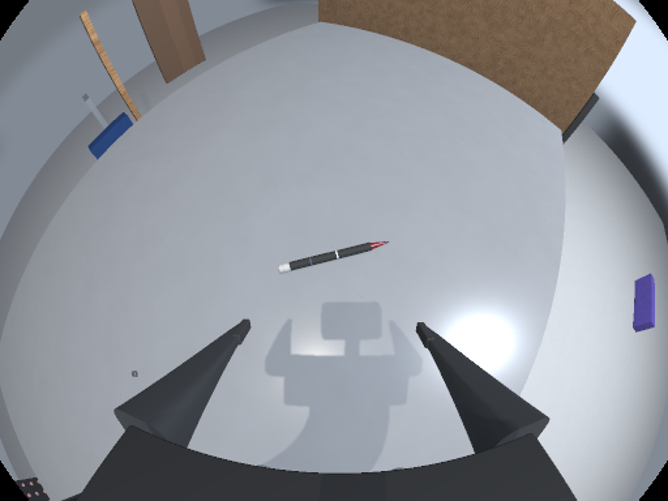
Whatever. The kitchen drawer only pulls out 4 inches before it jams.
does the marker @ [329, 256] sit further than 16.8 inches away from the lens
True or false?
false
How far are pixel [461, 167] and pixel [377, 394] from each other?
~15.2 inches
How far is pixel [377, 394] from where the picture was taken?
~9.8 inches
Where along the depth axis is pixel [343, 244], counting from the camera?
~12.6 inches
